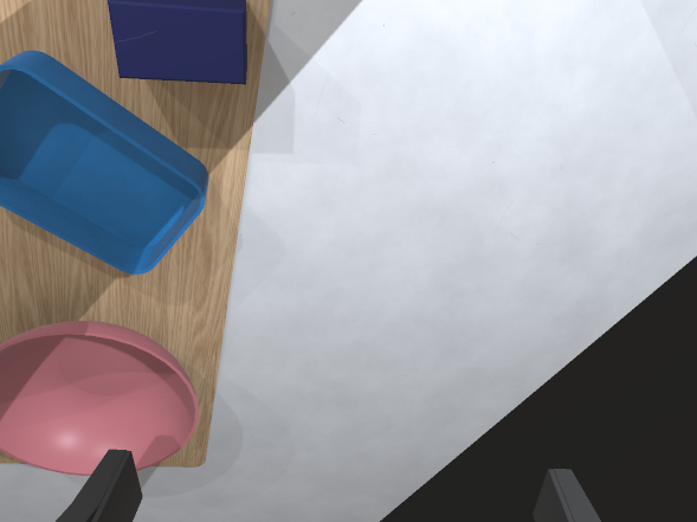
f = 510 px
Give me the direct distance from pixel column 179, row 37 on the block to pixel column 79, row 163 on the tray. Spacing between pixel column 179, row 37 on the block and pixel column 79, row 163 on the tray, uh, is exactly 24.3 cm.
24.3 cm
